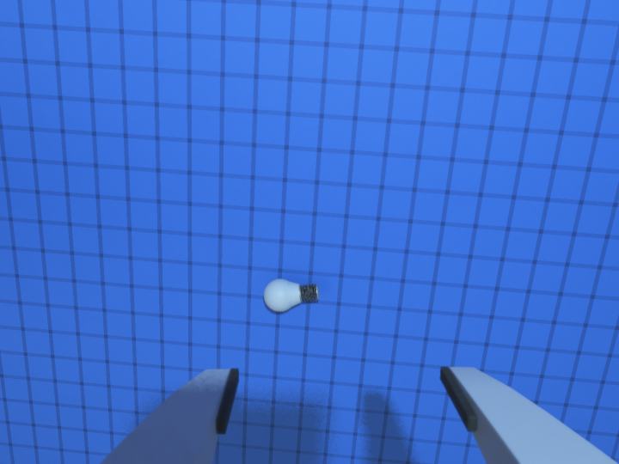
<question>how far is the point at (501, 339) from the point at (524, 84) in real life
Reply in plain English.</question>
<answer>6.5 inches</answer>
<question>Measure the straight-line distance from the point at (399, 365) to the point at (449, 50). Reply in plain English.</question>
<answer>Straight line: 8.1 inches.</answer>
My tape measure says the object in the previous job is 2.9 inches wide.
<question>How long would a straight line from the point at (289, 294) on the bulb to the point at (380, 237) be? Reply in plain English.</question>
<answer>Estimated: 2.7 inches.</answer>
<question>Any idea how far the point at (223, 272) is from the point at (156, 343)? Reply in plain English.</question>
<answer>I'd say 2.9 inches.</answer>
